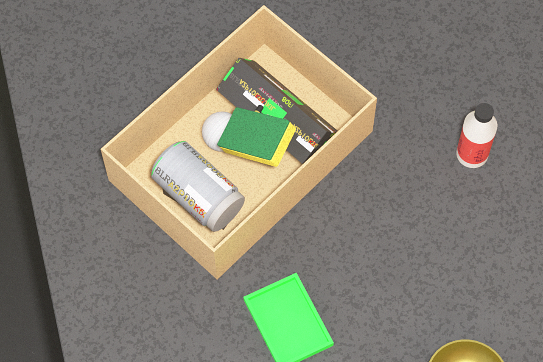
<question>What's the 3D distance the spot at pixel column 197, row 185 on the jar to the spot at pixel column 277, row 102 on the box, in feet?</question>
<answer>I get 0.7 feet.</answer>
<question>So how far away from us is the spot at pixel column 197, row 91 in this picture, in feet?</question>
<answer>Maybe 7.8 feet.</answer>
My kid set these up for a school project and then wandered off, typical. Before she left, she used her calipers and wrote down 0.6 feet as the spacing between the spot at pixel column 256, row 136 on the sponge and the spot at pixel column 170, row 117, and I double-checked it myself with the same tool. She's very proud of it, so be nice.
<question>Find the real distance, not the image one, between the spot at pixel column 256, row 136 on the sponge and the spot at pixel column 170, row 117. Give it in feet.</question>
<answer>You said it's 0.6 feet.</answer>
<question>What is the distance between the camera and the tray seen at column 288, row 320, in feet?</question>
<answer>The camera is 6.9 feet from the tray seen at column 288, row 320.</answer>
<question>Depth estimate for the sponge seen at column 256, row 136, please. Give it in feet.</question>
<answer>It's 6.9 feet away.</answer>
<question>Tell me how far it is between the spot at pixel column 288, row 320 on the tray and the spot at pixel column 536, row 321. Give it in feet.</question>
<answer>1.2 feet</answer>
